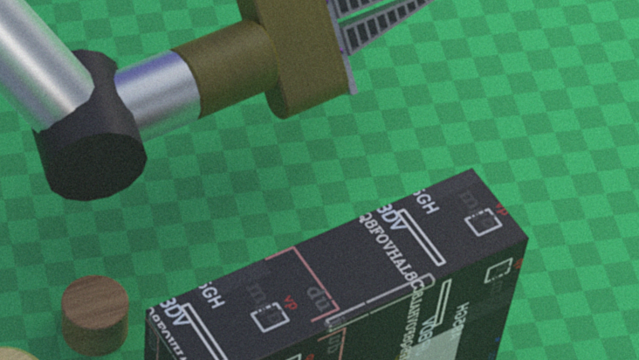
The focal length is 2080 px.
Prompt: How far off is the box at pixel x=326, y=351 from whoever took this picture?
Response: 1.134 m.

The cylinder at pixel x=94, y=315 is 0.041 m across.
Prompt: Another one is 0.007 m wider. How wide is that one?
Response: 0.048 m.

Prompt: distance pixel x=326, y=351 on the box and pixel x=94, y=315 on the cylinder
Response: 0.2 m.

